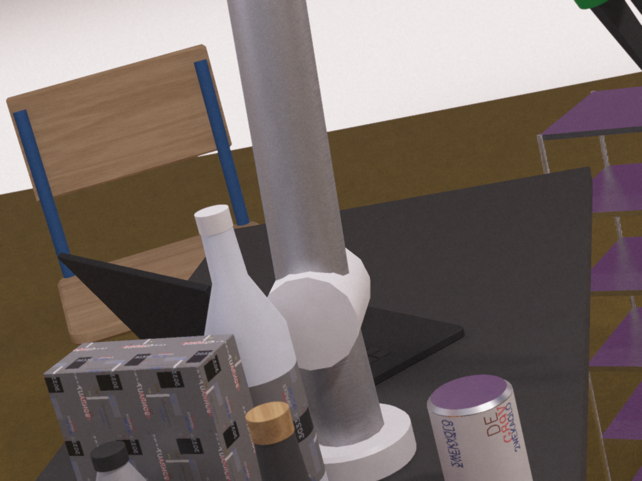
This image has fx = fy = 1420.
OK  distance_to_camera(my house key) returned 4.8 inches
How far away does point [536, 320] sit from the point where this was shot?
Depth: 63.7 inches.
